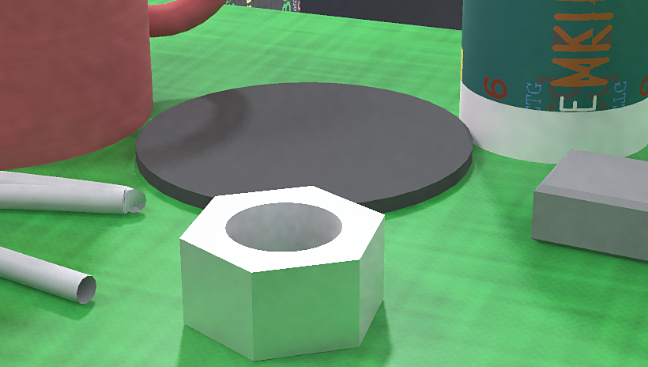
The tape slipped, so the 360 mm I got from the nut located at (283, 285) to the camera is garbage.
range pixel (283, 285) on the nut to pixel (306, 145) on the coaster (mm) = 108
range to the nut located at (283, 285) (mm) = 282
